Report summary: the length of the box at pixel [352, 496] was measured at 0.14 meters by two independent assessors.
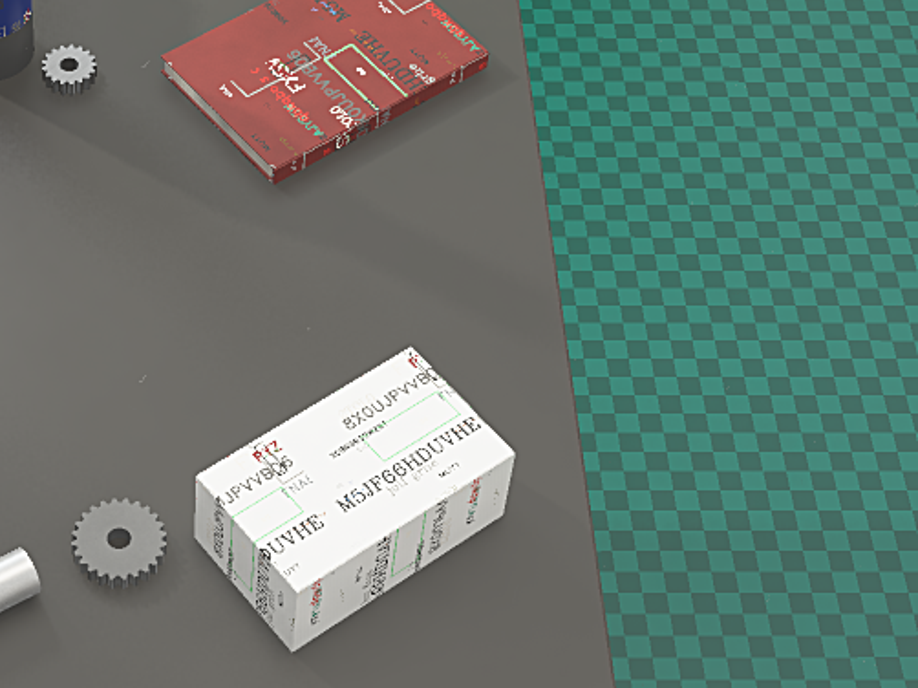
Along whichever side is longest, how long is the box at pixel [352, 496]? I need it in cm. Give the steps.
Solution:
Physical span = 14.0 cm (as stated)
There's nothing to calculate: the length is 14.0 cm.
